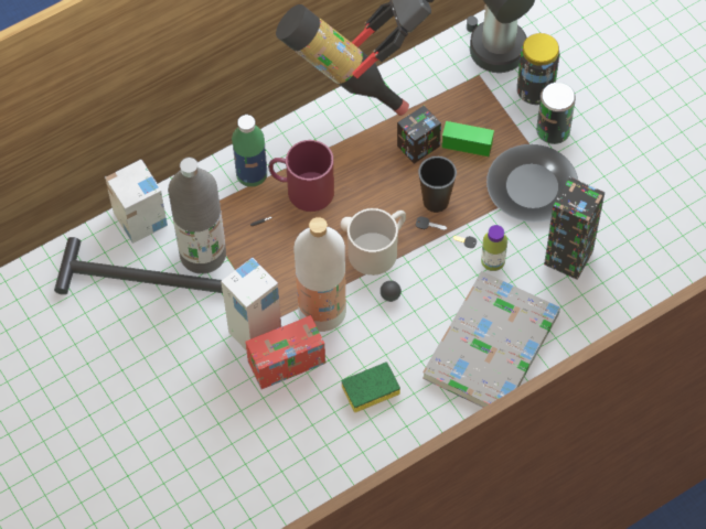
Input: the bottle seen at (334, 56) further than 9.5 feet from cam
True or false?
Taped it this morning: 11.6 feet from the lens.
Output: True.
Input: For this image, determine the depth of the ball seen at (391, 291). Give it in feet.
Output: 11.6
